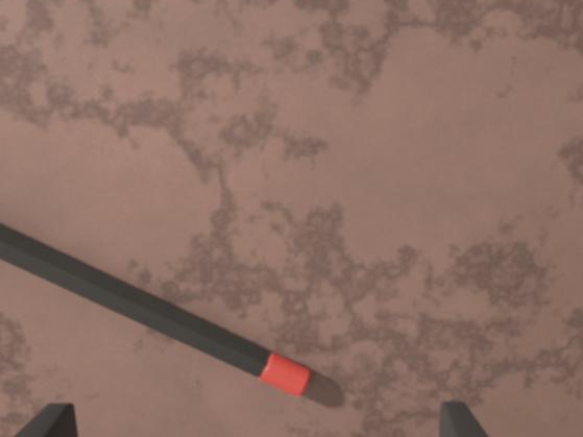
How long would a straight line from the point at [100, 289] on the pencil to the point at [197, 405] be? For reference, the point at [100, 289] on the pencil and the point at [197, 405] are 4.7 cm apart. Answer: 4.7 cm
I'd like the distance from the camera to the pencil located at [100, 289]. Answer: About 17.3 cm
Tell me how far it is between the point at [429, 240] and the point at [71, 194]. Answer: About 9.9 cm
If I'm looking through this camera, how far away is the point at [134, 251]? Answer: About 17.9 cm
